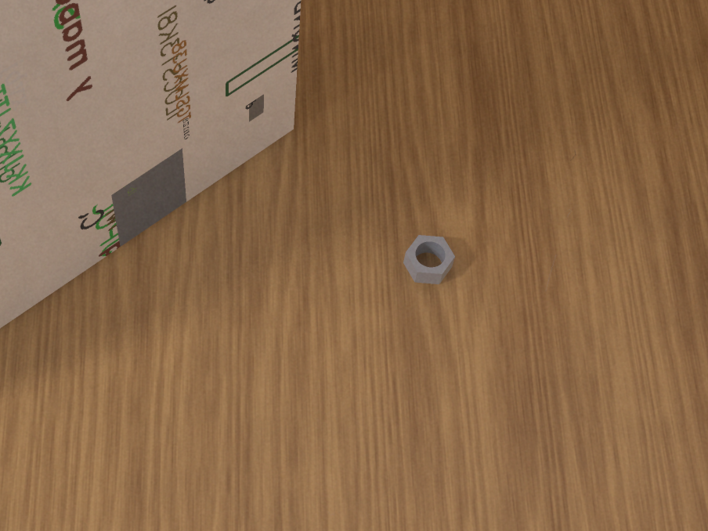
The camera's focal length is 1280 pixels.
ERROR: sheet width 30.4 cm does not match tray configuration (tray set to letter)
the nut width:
1.4 cm.
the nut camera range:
38.8 cm.
